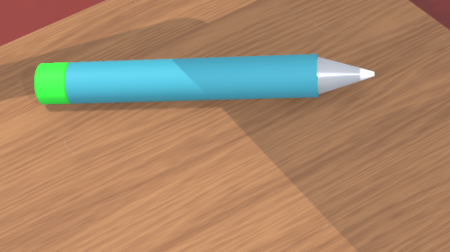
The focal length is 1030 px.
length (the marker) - 14.1cm
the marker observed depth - 42.2cm
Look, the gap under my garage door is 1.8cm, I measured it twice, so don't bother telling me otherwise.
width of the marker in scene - 1.7cm
